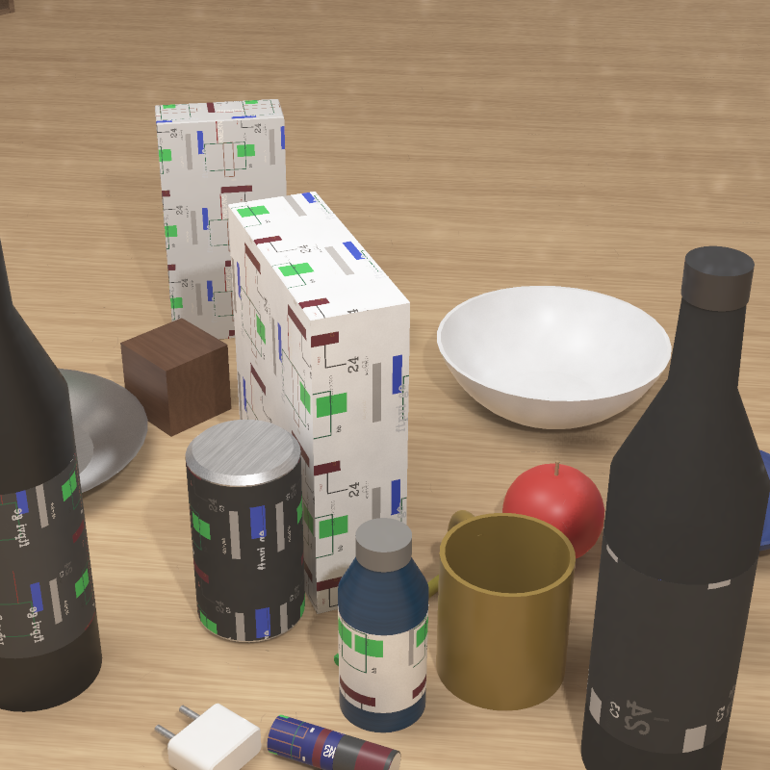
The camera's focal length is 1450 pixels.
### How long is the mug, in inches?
around 4.4 inches

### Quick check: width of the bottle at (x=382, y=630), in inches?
around 1.9 inches

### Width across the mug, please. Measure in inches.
around 2.9 inches

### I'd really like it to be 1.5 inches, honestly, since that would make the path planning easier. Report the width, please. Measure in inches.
around 2.9 inches

